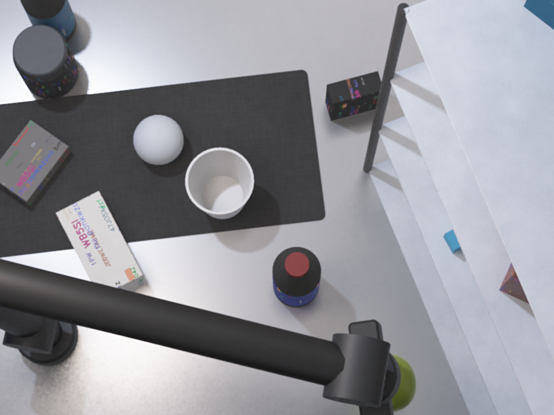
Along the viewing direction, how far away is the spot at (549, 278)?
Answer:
Close to 4.5 feet.
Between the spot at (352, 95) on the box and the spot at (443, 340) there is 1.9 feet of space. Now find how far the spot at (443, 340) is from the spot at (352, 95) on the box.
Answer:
1.9 feet, as you mentioned.
